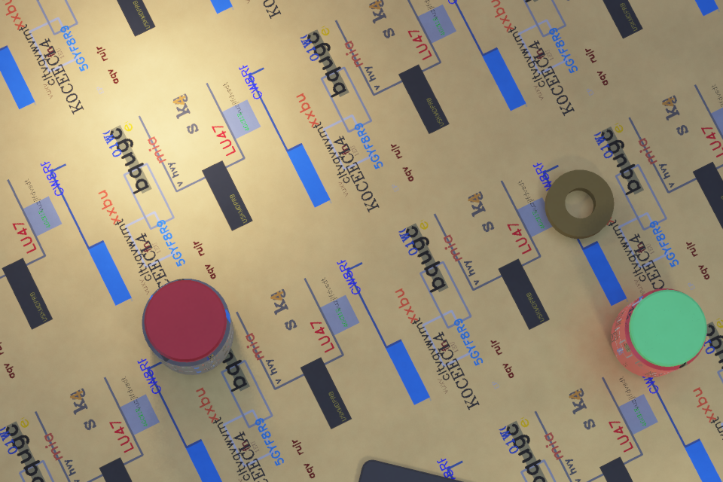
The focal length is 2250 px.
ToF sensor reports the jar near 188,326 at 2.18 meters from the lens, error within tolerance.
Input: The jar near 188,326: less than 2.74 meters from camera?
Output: yes
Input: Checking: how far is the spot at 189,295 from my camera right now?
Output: ~2.18 meters
